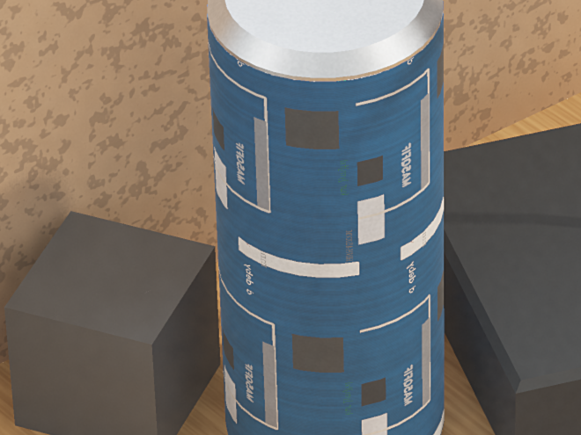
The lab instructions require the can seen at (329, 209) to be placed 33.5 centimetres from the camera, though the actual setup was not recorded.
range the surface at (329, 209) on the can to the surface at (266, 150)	2 centimetres.
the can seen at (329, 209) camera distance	95.2 centimetres.
